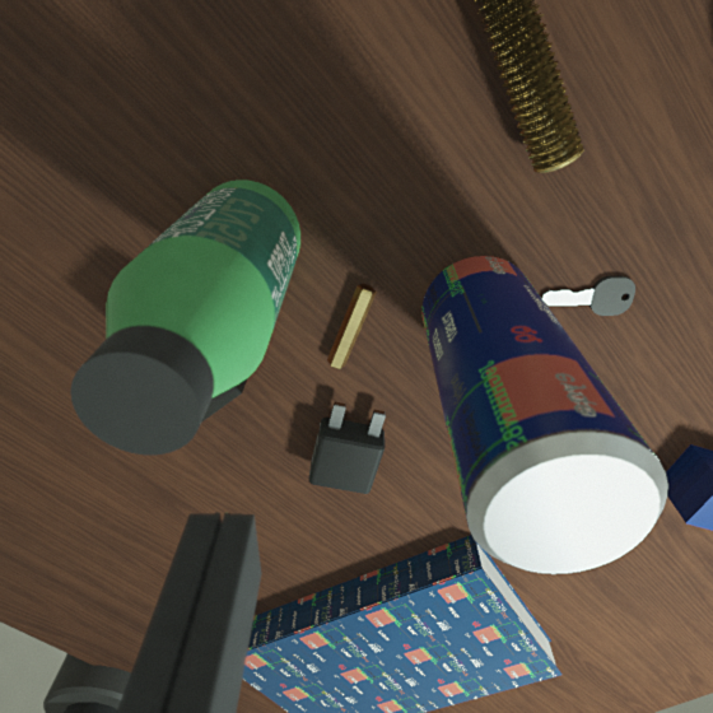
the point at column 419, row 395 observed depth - 28 cm.
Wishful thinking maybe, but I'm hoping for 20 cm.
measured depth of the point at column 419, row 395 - 28 cm.
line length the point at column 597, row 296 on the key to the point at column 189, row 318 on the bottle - 20 cm.
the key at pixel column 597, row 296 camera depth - 24 cm.
